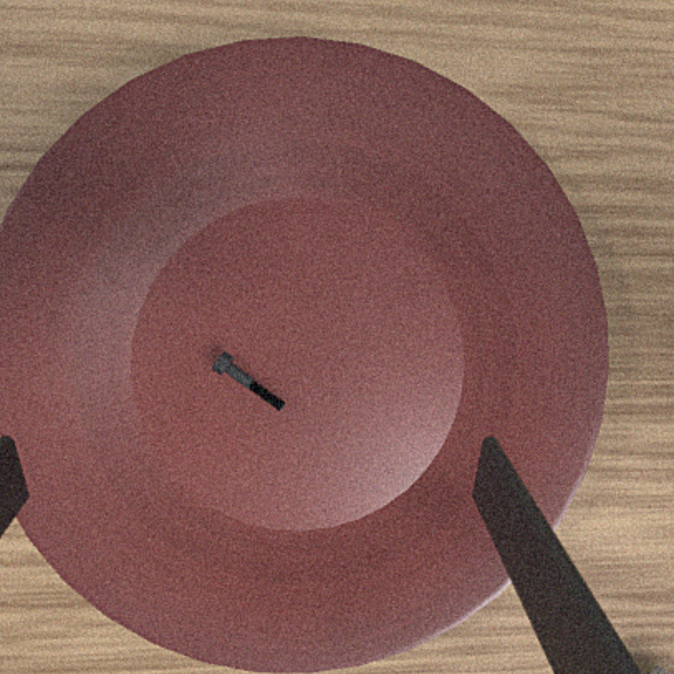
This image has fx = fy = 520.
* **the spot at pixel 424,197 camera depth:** 212 mm
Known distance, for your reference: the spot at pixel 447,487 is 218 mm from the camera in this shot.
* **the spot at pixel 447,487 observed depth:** 218 mm
